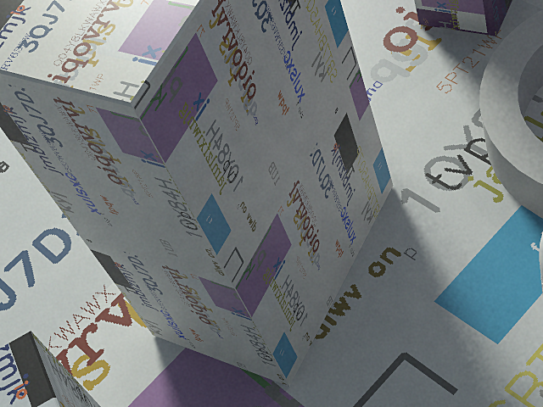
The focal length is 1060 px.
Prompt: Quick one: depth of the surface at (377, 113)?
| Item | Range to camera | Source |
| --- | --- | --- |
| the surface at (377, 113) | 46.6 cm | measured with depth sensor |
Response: According to the information above, 46.6 cm.

